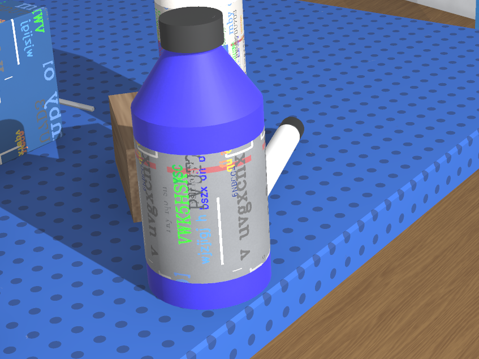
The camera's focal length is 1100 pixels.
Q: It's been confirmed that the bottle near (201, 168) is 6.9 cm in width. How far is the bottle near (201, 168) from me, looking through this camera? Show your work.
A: Actual size ~ 6.9 cm (your figure)
Edges: (136, 163), (265, 152)
Apparent size = sqrt((265 - 136)**2 + (163 - 152)**2) = 129 px
Depth = focal length * actual size / apparent size = 1100 * 6.9 / 129 = 58.8 cm
